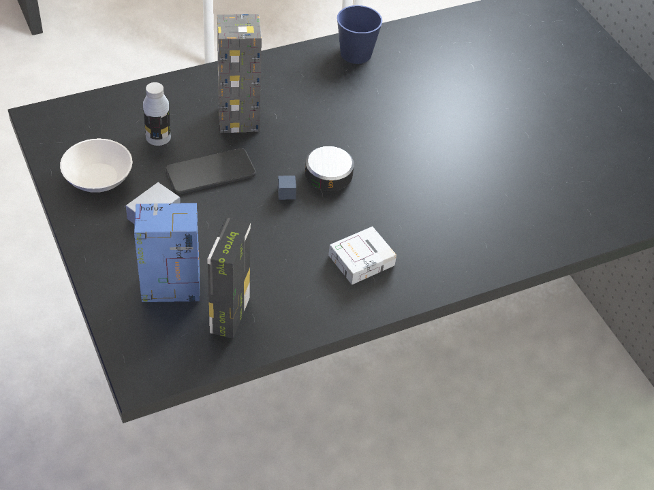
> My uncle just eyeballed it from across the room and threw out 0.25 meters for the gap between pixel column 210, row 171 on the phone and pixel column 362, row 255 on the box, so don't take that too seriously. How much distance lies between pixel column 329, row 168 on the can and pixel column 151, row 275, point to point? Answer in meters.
0.4
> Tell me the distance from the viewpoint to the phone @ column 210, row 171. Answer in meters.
1.88
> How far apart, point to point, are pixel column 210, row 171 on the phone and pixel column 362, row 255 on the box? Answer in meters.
0.33
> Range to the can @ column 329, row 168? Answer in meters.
1.87
